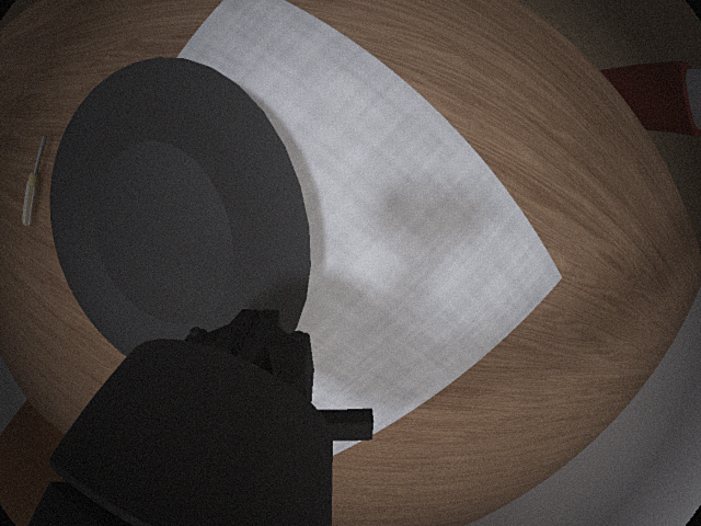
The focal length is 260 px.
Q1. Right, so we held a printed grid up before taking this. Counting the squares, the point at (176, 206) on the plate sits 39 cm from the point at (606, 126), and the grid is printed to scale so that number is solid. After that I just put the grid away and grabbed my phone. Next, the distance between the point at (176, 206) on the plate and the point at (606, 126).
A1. I get 39 cm.

